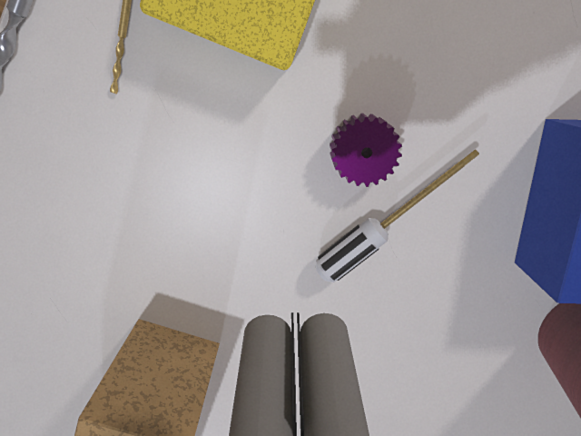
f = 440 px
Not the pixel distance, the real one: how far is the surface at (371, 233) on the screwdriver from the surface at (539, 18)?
around 0.139 m

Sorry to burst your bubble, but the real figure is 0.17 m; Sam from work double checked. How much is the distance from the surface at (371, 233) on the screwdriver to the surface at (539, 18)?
0.17 m

